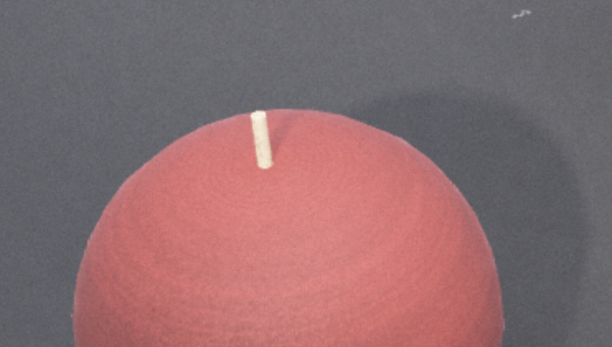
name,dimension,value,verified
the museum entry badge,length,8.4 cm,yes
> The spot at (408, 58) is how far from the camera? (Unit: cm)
around 94 cm
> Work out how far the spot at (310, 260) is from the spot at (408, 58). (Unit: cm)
around 15.6 cm
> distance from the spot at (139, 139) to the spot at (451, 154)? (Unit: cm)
around 6.2 cm
